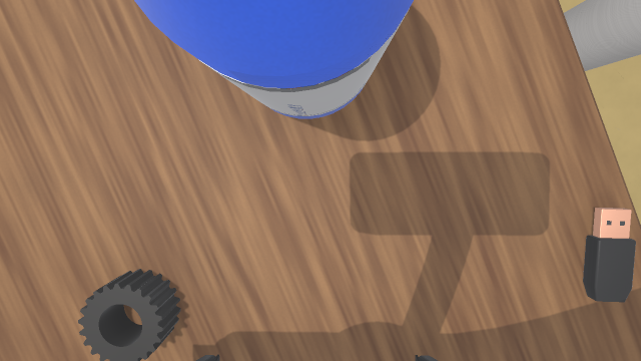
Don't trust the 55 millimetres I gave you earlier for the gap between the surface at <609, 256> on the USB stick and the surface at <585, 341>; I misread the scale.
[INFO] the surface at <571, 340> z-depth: 176 millimetres.
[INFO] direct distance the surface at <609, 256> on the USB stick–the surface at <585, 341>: 41 millimetres.
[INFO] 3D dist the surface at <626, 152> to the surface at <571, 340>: 1071 millimetres.
